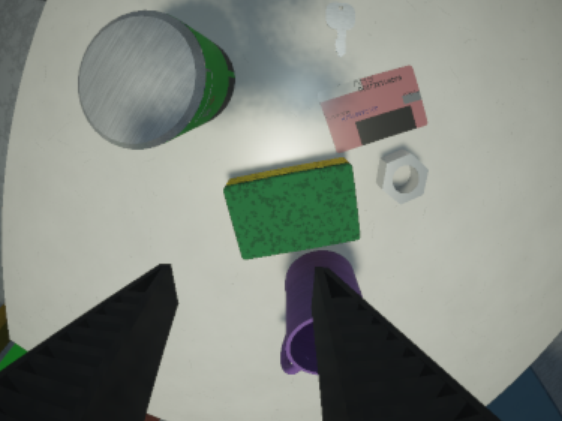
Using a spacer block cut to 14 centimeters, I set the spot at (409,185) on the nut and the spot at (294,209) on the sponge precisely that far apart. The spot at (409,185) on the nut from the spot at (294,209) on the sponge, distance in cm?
From what you told me, 14 centimeters.

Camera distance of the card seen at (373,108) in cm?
33 centimeters from the camera.

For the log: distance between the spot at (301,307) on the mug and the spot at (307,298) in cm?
It comes to 1.2 centimeters.

